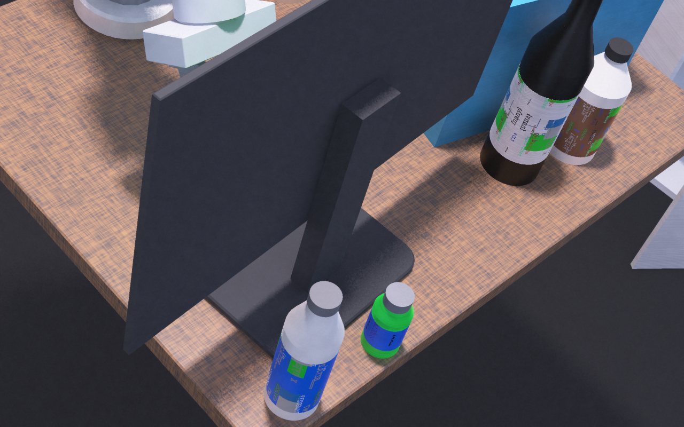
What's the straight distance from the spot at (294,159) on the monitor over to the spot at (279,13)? 52.8 cm.
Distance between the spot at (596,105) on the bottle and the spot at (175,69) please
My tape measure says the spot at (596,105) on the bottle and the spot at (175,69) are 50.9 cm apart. 50.9 cm.
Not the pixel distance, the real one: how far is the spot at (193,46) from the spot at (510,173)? 45.4 cm.
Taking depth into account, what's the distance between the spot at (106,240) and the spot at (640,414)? 144.6 cm.
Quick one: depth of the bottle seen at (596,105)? 136.2 cm.
